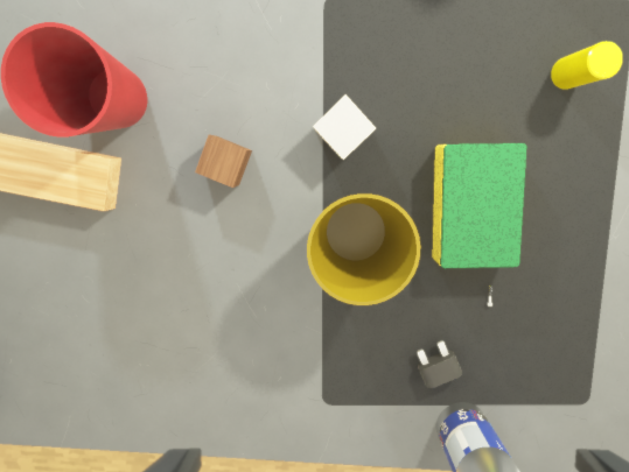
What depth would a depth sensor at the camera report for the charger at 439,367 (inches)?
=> 18.9
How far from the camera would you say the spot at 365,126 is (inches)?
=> 16.8
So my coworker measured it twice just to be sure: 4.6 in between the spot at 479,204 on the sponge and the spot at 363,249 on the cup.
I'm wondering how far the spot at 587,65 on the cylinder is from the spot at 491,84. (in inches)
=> 3.4
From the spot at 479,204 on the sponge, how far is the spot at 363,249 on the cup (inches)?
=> 4.6
